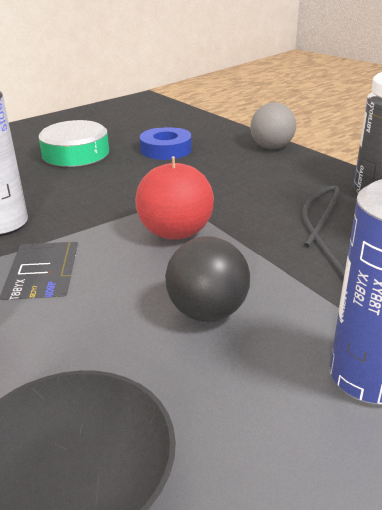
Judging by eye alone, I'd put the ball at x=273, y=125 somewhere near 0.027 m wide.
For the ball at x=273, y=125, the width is 0.057 m.
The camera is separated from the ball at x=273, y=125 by 0.668 m.
